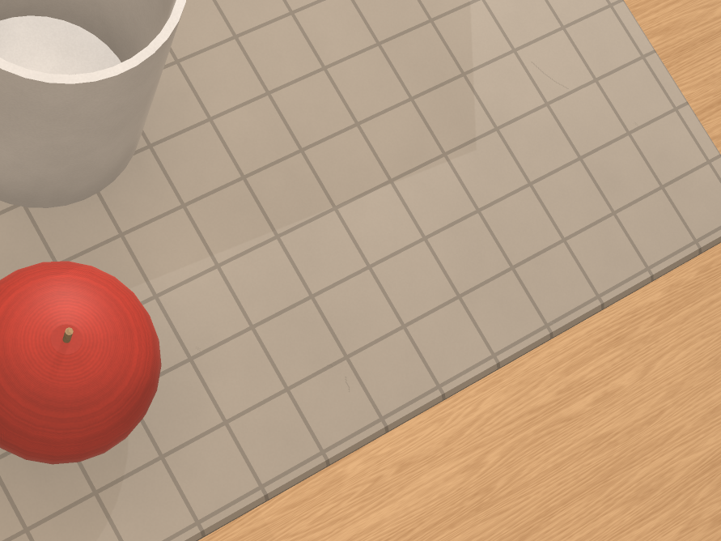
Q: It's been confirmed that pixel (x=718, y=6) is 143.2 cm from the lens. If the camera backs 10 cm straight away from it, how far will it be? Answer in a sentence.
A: Going by the figure you gave, it's 153.2 cm.
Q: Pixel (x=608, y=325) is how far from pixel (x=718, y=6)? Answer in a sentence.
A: The direct distance between pixel (x=718, y=6) and pixel (x=608, y=325) works out to 37.7 cm.
